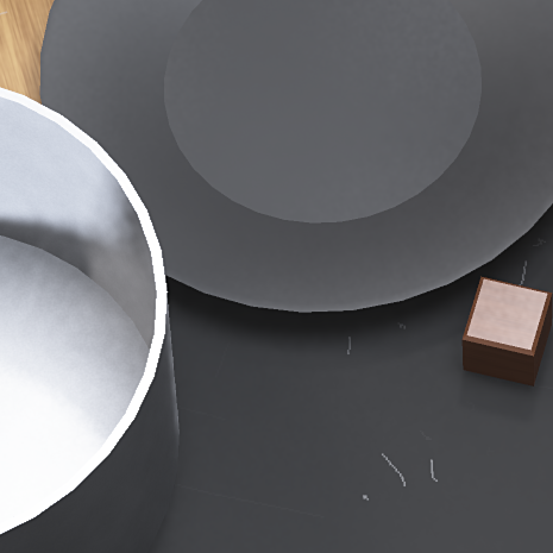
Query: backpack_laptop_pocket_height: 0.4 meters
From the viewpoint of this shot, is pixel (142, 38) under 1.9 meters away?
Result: Yes.
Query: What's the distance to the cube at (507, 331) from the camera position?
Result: 1.5 meters.
